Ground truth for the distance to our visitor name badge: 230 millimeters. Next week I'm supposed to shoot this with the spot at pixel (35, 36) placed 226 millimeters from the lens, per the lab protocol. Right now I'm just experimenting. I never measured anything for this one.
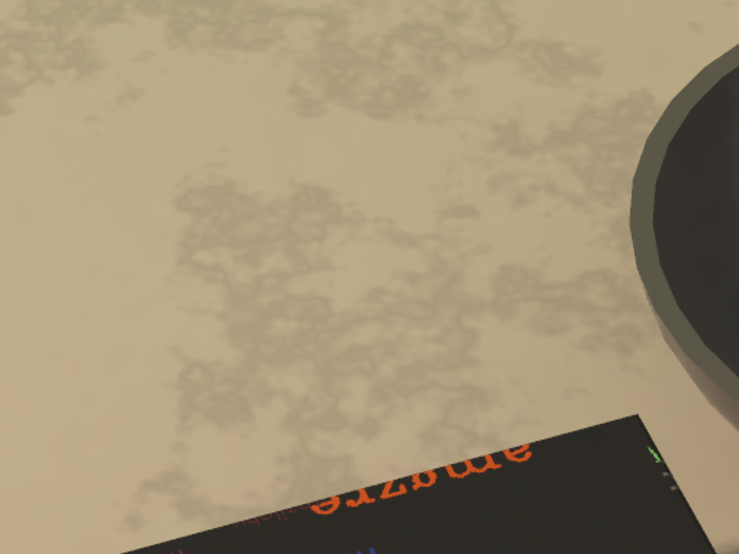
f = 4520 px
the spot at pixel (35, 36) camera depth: 645 millimeters
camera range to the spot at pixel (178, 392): 595 millimeters
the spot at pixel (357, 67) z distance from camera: 640 millimeters
